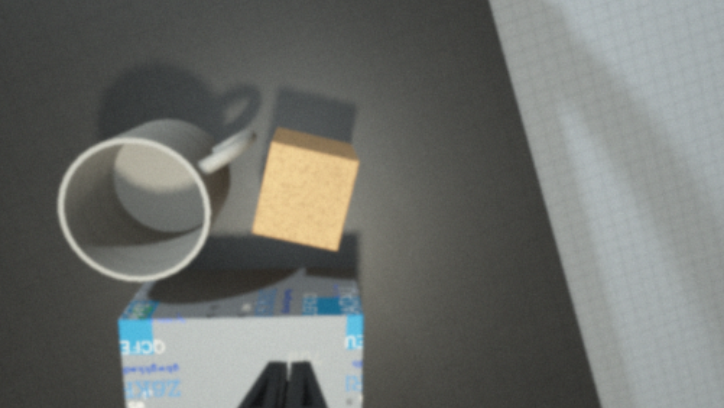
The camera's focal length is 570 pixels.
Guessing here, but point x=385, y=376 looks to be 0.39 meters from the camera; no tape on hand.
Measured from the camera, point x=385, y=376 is 0.507 meters away.
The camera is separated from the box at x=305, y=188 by 0.38 meters.
